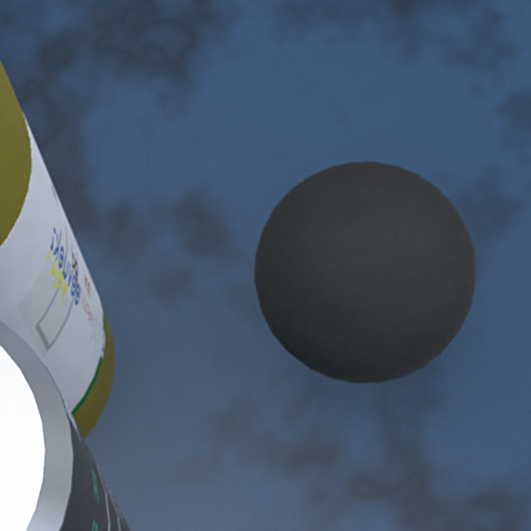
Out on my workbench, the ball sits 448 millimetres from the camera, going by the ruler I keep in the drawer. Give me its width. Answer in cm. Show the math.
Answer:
Depth ≈ 44.8 cm (your figure)
Endpoints: (254, 272), (475, 272)
Size in the image = 475 − 254 = 221 px
Focal length ≈ 2110 px
Real size = depth × size in the image / focal length = 44.8 × 221 / 2110 = 4.7 cm
